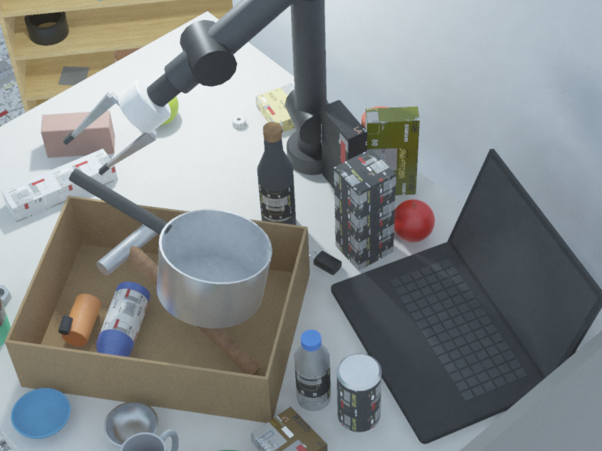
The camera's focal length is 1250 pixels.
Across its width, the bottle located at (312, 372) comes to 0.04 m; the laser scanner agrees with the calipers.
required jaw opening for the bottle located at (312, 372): 0.04 m
